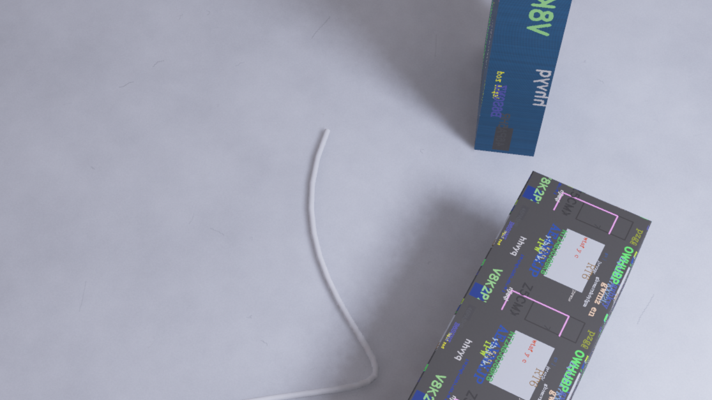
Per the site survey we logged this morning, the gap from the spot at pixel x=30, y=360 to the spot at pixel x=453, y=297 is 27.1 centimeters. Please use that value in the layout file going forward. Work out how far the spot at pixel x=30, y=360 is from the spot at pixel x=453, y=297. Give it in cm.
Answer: 27.1 centimeters.
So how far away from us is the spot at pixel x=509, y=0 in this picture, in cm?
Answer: 70.7 centimeters.
